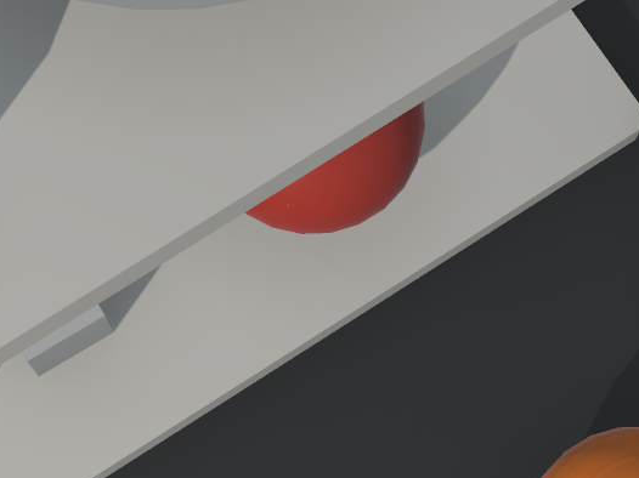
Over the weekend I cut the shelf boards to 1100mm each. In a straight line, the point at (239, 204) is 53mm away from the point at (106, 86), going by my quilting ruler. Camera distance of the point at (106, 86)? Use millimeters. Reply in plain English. 585mm from the camera.
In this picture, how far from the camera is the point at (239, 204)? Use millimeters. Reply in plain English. Depth: 583mm.
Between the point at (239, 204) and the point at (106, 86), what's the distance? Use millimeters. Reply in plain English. It's 53mm, as stated.
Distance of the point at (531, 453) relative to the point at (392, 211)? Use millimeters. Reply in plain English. I get 123mm.
